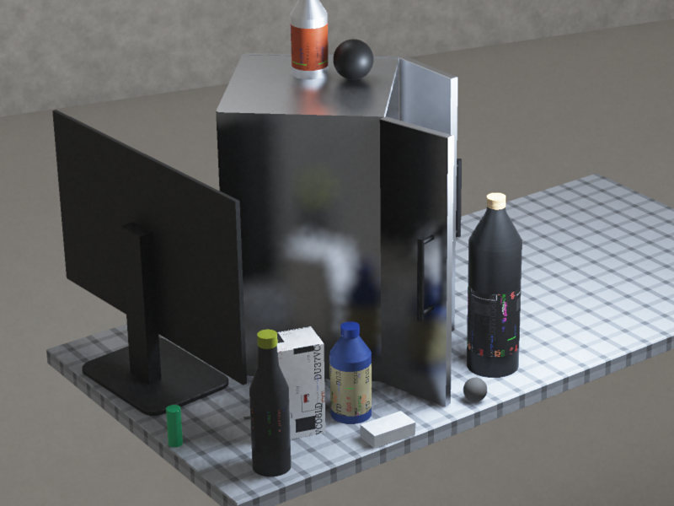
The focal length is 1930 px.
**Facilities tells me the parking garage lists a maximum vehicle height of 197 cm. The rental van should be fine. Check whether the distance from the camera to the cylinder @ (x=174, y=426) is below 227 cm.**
nope

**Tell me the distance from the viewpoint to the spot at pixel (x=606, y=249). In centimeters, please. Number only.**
367

